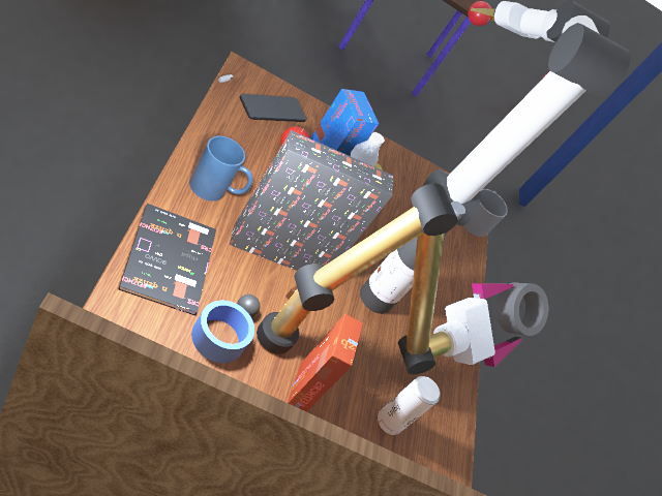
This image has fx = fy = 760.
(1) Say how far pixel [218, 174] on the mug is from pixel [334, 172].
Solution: ~26.5 cm.
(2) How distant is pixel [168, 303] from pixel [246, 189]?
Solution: ~30.8 cm.
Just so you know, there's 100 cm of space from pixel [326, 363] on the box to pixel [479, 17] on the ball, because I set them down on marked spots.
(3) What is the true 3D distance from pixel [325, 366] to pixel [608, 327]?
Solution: ~207 cm.
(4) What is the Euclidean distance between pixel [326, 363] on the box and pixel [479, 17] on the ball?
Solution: 100 cm.
